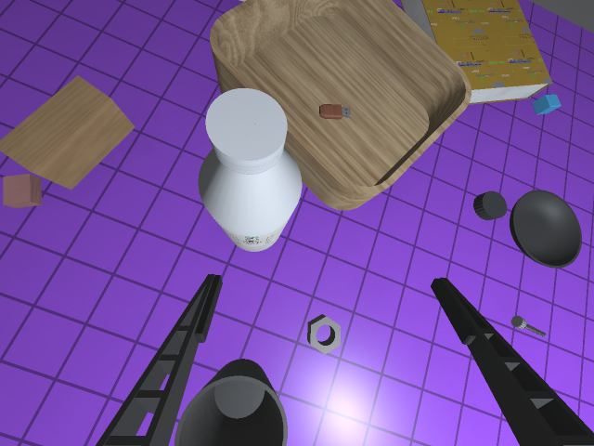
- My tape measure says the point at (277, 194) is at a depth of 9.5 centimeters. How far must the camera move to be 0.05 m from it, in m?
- 0.045 m.
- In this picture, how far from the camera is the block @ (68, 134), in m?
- 0.168 m.
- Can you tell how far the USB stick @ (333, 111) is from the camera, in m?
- 0.237 m.
